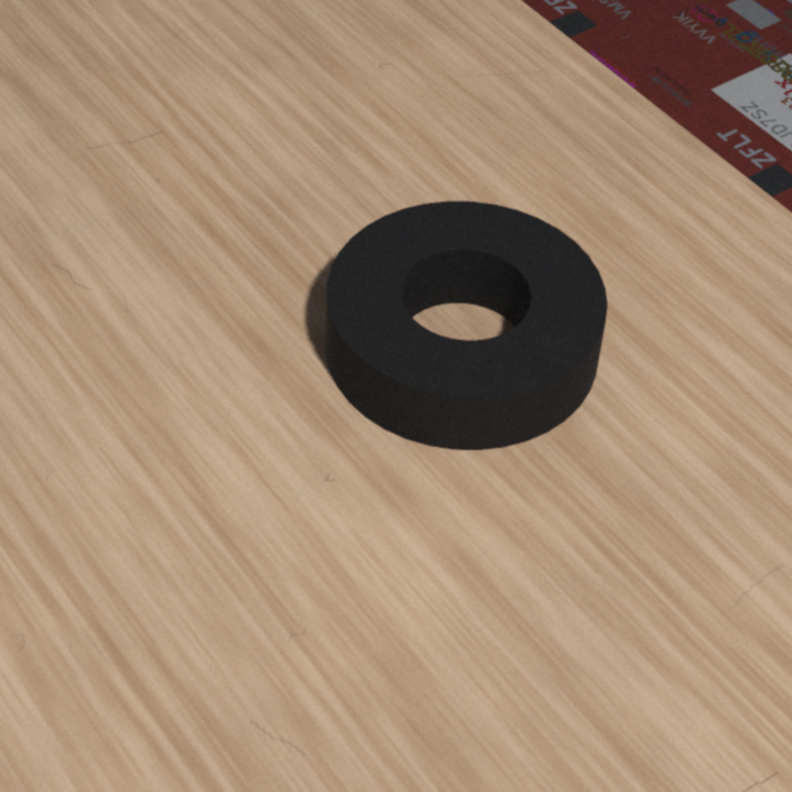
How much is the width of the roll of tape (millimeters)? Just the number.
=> 67
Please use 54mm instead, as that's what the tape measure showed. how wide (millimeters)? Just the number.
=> 54
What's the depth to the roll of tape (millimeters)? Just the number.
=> 346
